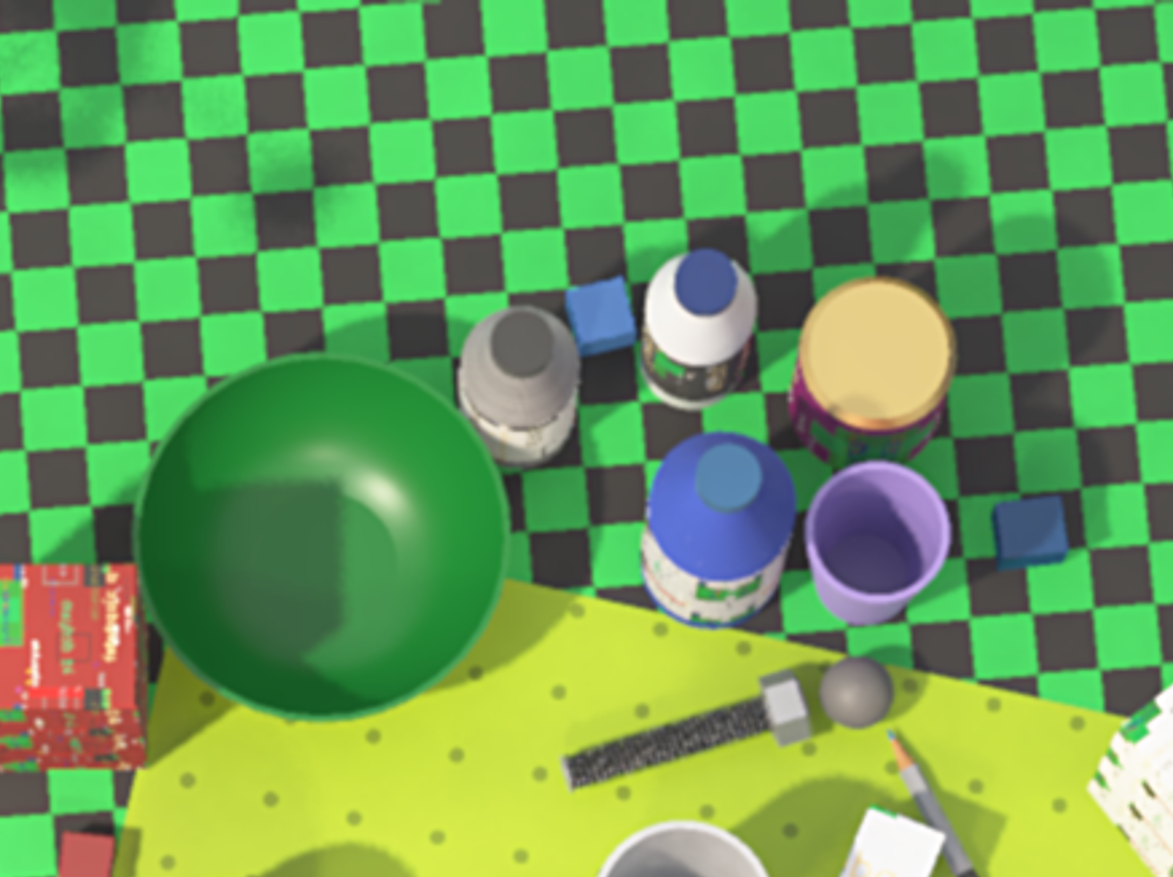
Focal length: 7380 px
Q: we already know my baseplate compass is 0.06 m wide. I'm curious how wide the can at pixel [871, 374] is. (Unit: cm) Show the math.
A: Depth: about 348.5 cm
Endpoints: (797, 351), (942, 399)
Size in pixels = sqrt((942 - 797)^2 + (399 - 351)^2) = 153 px
Physical size = depth * size in pixels / focal length = 348.5 * 153 / 7380 = 7.2 cm
